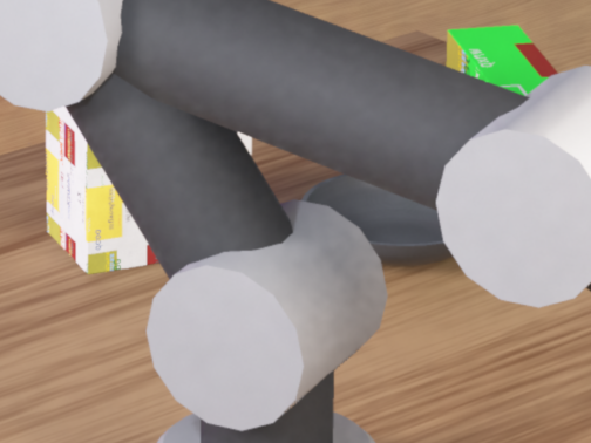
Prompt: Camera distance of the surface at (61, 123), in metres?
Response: 2.12

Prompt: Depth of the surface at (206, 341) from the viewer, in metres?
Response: 1.78

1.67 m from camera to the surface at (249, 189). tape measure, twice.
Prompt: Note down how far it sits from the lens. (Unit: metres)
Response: 1.67

